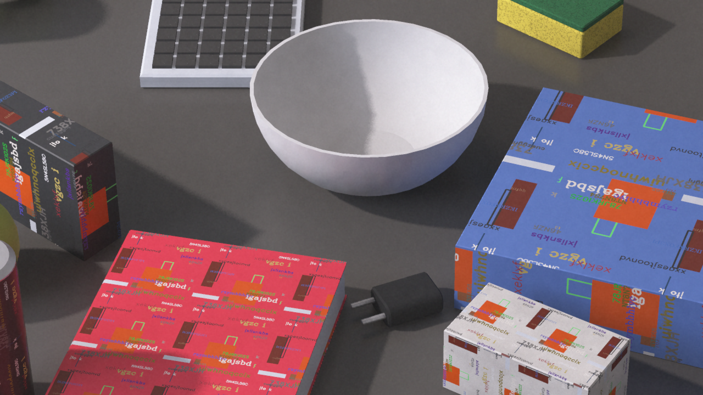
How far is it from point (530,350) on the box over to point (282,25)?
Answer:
Point (530,350) on the box and point (282,25) are 1.6 ft apart.
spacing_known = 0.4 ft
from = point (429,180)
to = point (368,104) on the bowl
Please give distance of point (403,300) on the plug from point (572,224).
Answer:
Straight-line distance, point (403,300) on the plug to point (572,224): 0.4 ft.
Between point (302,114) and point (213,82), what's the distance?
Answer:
The straight-line distance between point (302,114) and point (213,82) is 0.3 ft.
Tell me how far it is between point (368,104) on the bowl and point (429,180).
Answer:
The 3D distance between point (368,104) on the bowl and point (429,180) comes to 0.4 ft.
